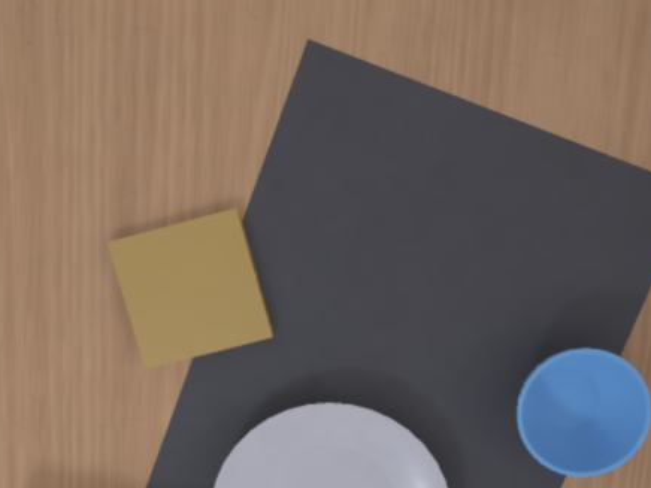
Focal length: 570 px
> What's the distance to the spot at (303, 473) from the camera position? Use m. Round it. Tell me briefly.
Estimated at 0.4 m.
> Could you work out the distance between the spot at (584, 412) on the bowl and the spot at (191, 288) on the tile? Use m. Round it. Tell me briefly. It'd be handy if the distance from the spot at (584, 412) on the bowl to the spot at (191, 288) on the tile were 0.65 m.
Approximately 0.28 m.
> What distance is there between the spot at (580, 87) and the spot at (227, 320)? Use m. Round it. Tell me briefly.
Close to 0.28 m.
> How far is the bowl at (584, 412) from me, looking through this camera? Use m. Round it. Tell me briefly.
0.39 m, roughly.
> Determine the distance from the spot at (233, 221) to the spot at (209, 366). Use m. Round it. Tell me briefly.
~0.1 m
